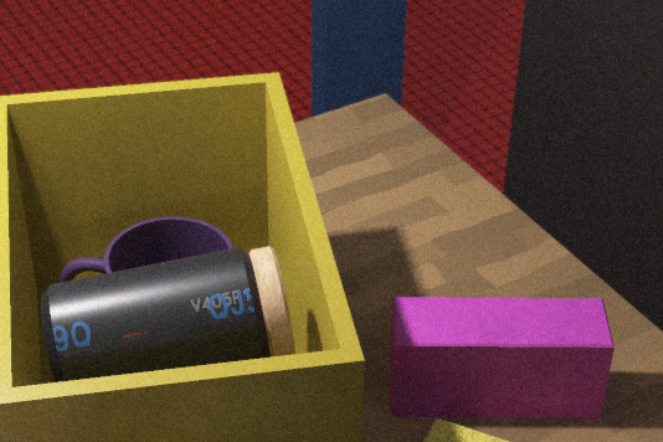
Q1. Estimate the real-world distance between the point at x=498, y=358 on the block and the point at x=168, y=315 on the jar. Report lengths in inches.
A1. Measured in 3D, the distance from the point at x=498, y=358 on the block to the point at x=168, y=315 on the jar is 9.5 in.

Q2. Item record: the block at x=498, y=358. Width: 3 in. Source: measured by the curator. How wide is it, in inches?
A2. The physical width of the block at x=498, y=358 comes out to 3 in.

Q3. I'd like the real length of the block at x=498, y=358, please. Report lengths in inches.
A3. The true length of the block at x=498, y=358, not its pixel size, is 5.4 in.

